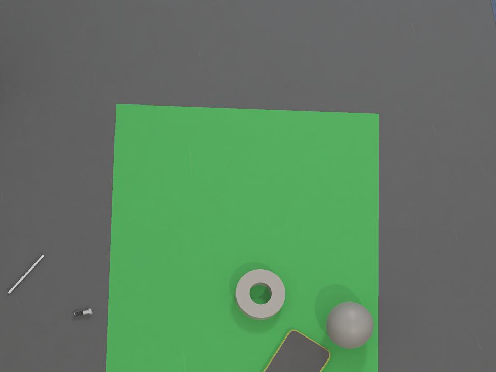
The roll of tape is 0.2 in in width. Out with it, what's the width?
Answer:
It looks closer to 0.2 ft, so I'd double-check that 0.2 in.
